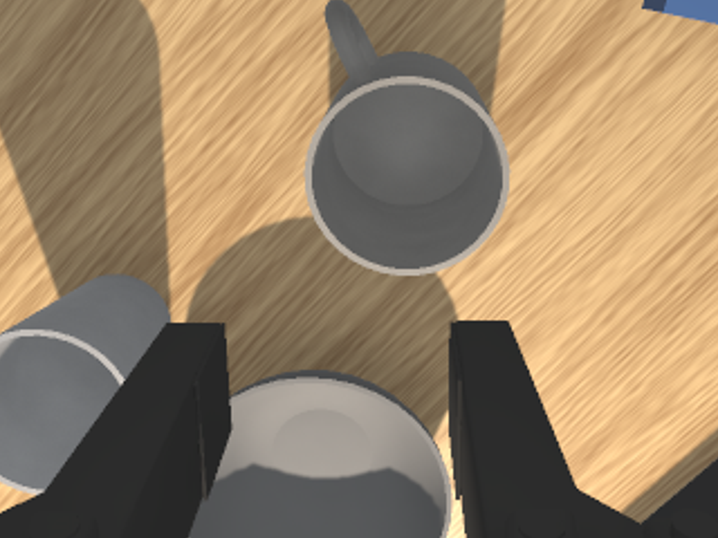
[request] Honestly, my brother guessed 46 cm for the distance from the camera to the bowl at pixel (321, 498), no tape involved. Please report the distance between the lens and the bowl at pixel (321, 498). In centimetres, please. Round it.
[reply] 53
